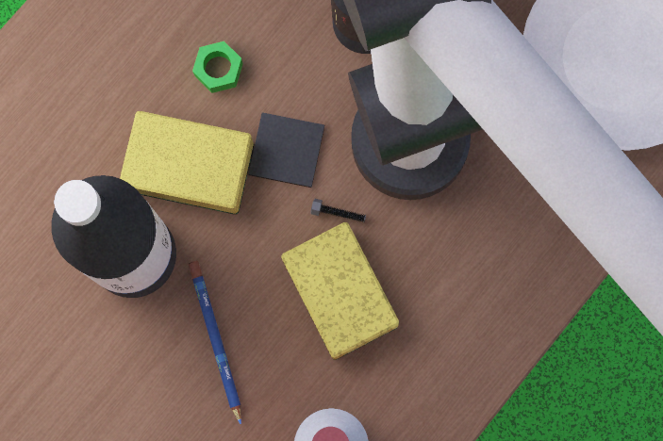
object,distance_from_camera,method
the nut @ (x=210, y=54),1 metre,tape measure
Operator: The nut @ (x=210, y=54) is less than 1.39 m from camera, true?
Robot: yep
